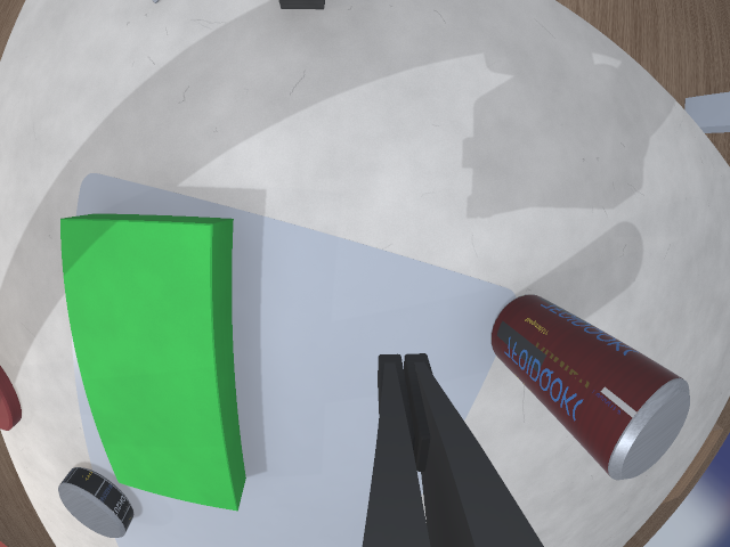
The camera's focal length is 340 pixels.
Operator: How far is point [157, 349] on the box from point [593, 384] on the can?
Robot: 219 mm
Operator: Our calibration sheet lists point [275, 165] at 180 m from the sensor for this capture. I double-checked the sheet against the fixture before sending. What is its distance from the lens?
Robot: I think there's been a mix-up: it looks like 182 mm, not 180 m.
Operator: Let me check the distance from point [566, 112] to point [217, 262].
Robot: 245 mm
